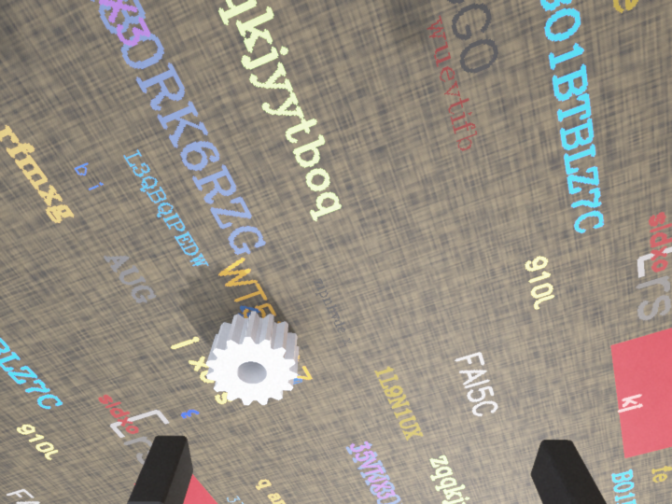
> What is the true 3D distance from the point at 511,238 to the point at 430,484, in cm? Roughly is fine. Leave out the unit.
15
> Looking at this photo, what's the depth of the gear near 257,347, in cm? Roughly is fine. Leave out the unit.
18
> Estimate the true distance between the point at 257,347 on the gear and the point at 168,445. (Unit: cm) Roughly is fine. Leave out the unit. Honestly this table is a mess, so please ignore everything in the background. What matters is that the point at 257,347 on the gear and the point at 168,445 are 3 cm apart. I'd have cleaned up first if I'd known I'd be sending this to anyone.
3
